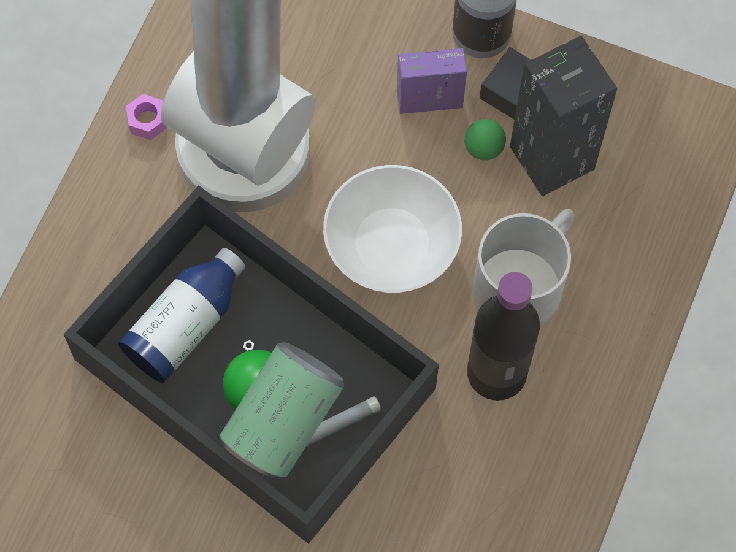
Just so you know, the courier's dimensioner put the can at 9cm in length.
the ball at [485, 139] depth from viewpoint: 148cm.
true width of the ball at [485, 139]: 3cm.
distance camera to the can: 133cm.
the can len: 9cm.
